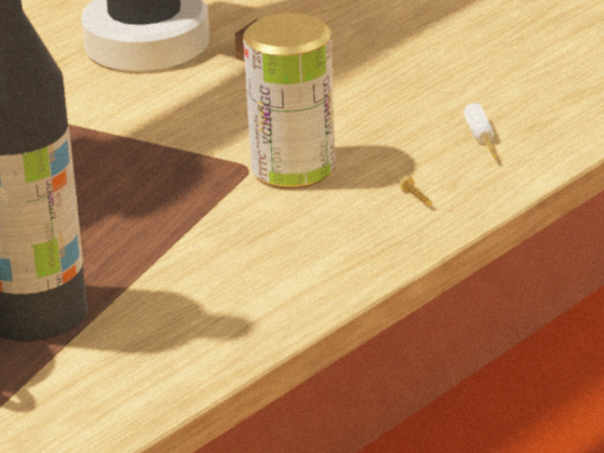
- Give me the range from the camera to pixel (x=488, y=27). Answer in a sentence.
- The z-distance from the camera to pixel (x=488, y=27) is 2.08 m.
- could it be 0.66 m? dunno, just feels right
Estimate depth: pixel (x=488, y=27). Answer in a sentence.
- In camera coordinates, pixel (x=488, y=27) has a depth of 2.08 m.
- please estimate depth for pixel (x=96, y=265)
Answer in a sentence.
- In camera coordinates, pixel (x=96, y=265) has a depth of 1.77 m.
